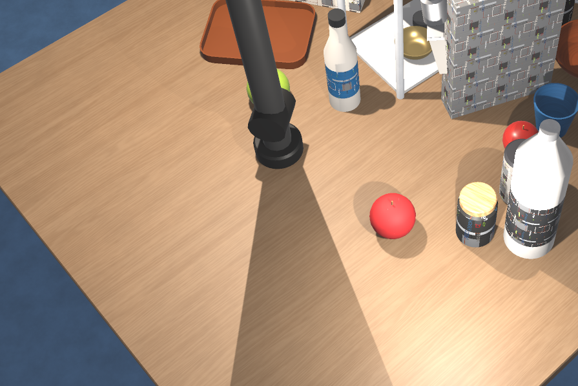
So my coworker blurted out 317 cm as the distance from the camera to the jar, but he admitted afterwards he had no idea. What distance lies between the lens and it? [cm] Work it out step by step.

Actual span ≈ 6.4 cm
Opposite edges: (456, 213), (496, 216)
Apparent span = √((496 - 456)² + (216 - 213)²) = 40 px
Focal length ≈ 920 px
Depth = focal length × actual span / apparent span = 920 × 6.4 / 40 = 147.2 cm
